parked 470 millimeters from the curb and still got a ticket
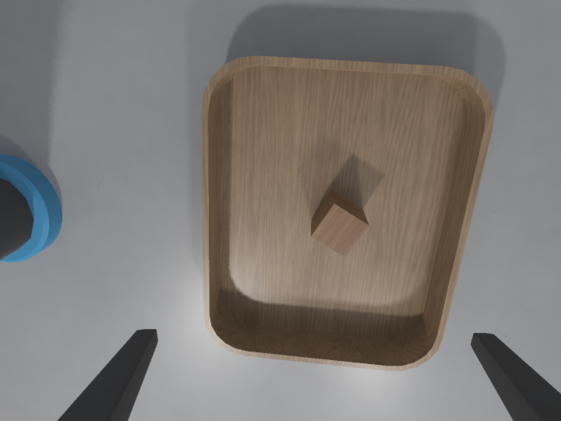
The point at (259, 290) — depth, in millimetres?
About 327 millimeters from the camera.

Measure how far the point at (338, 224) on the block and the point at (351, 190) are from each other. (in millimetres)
Close to 40 millimeters.

